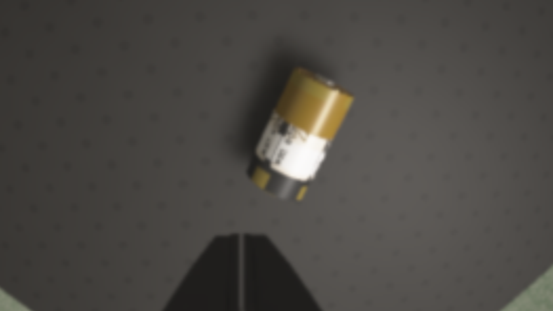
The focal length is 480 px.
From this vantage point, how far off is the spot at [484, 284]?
around 32.6 cm
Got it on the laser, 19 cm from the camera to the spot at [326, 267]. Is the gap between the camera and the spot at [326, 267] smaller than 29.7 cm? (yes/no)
yes
